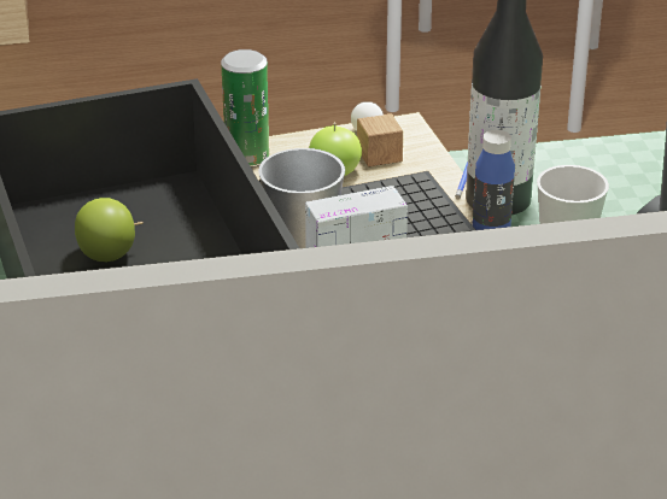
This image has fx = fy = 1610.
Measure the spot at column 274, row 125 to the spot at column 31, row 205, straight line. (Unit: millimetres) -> 1496
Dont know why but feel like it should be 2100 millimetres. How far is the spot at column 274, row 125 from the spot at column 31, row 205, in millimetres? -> 1496
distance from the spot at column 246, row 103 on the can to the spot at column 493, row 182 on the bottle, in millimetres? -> 312
